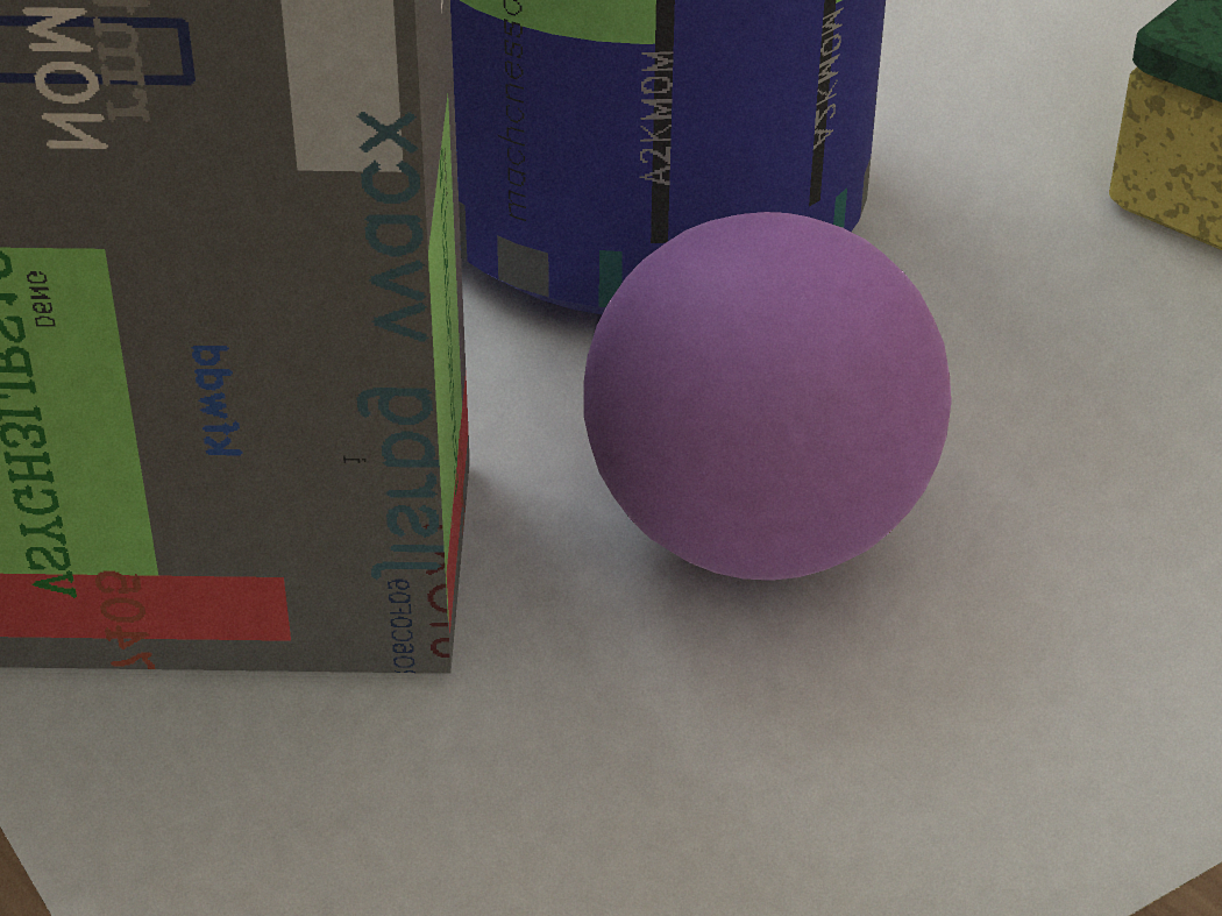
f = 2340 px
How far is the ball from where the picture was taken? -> Estimated at 10.5 in.
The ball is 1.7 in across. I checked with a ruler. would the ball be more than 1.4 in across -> Yes.
